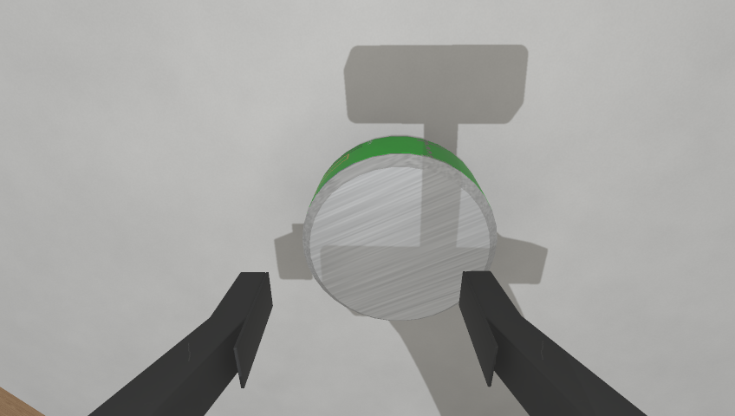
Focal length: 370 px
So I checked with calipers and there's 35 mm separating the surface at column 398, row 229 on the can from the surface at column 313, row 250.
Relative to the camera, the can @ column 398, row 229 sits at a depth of 142 mm.
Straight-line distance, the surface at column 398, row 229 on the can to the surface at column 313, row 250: 35 mm.
